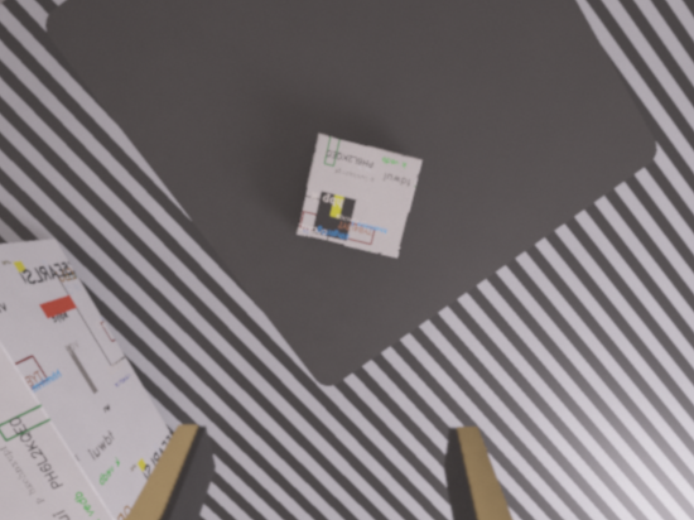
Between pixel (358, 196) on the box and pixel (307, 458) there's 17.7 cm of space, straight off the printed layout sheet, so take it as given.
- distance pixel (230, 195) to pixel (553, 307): 21.8 cm
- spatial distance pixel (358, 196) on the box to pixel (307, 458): 17.7 cm
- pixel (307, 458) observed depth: 29.9 cm
